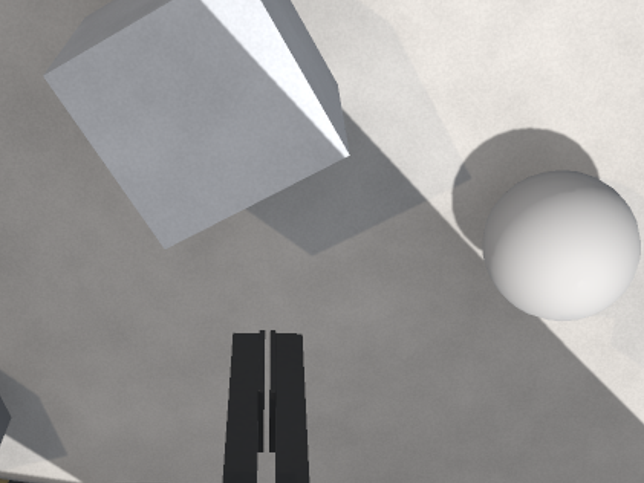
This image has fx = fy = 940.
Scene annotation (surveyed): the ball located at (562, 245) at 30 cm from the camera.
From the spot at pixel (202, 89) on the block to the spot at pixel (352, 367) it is 16 cm.
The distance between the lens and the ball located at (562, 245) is 30 cm.
